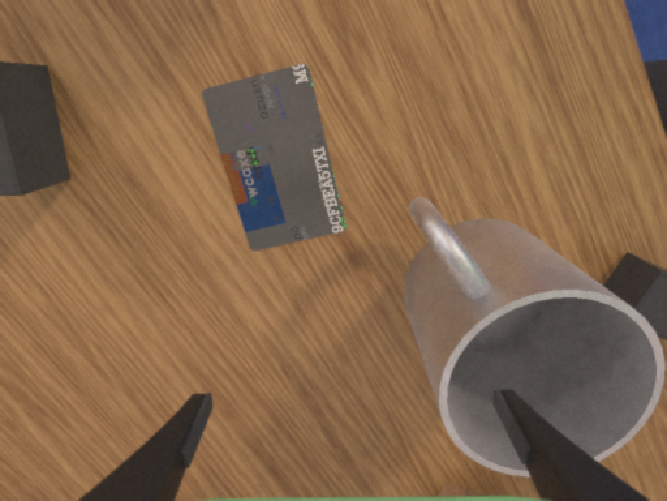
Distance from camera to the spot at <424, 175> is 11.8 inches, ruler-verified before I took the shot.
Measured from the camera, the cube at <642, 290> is 11.4 inches away.
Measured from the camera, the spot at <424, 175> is 11.8 inches away.
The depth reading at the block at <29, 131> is 10.2 inches.
